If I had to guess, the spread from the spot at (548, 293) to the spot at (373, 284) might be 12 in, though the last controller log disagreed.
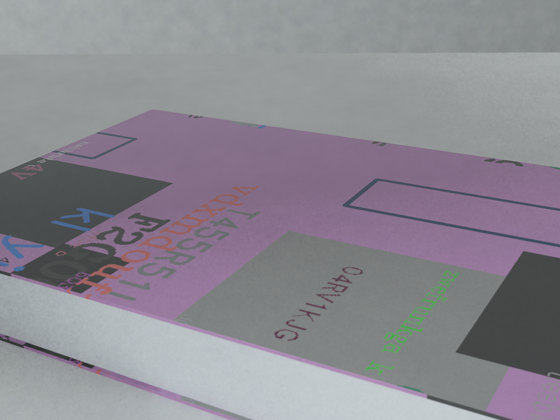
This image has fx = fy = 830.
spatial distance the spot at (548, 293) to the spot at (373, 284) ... 1.6 in.
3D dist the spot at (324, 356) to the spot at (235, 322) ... 1 in.
